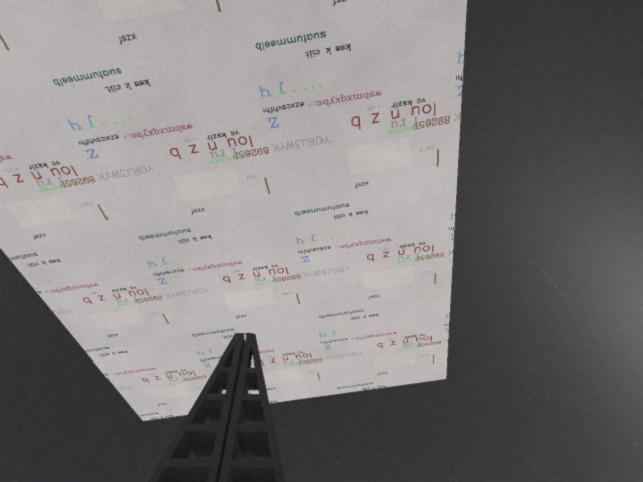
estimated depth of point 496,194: 20 centimeters
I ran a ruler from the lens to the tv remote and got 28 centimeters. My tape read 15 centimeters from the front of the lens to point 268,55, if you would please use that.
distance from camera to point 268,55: 15 centimeters
